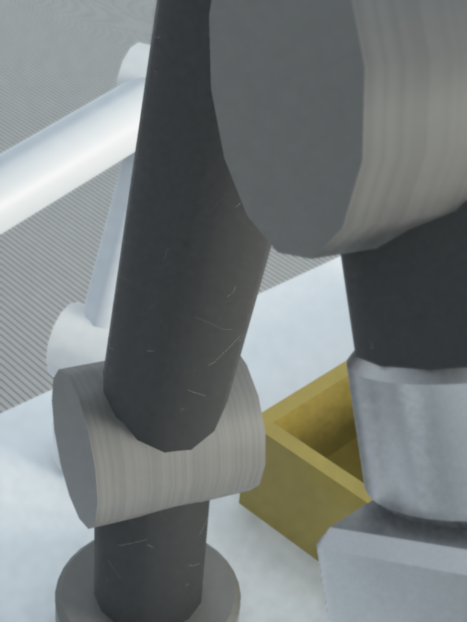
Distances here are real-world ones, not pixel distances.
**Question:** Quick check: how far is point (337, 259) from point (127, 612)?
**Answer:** The distance is about 0.51 meters.

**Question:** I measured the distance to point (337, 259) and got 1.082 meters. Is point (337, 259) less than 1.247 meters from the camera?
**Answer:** yes

